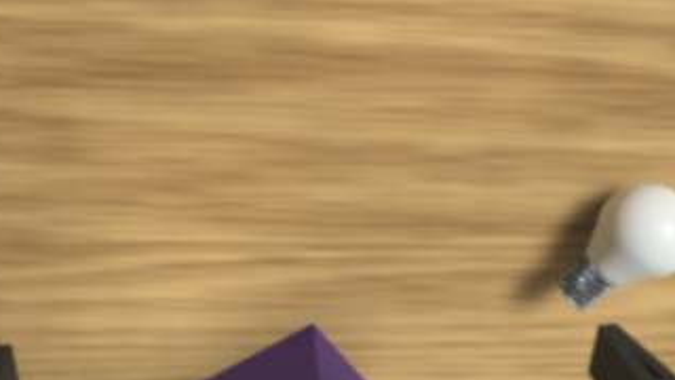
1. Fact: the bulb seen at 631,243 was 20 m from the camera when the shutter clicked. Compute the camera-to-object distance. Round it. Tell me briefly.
20 m can't be right. It looks like about 20 cm.
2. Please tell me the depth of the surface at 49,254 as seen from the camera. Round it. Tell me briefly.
Estimated at 21 cm.
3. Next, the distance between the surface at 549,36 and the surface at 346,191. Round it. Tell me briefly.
My estimate is 6 cm.
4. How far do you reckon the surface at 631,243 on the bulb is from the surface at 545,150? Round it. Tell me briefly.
Straight line: 3 cm.
